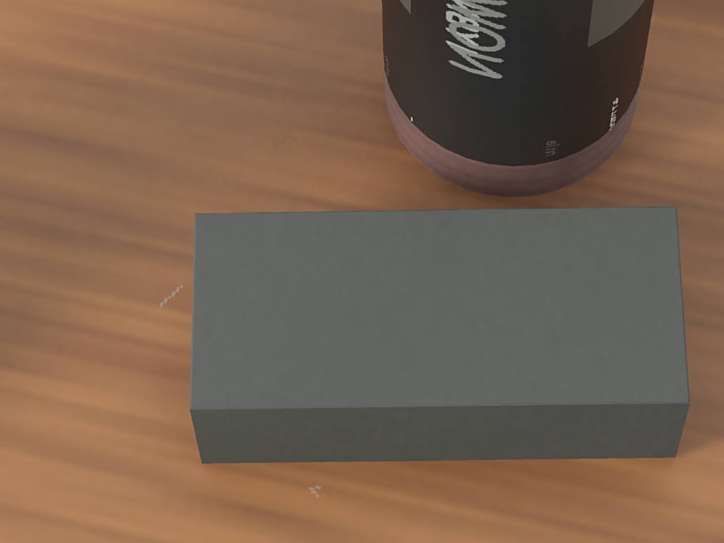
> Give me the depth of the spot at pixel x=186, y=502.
Maybe 519mm.
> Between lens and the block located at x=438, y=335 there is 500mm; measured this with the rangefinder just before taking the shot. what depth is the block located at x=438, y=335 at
The camera is 500mm from the block located at x=438, y=335.
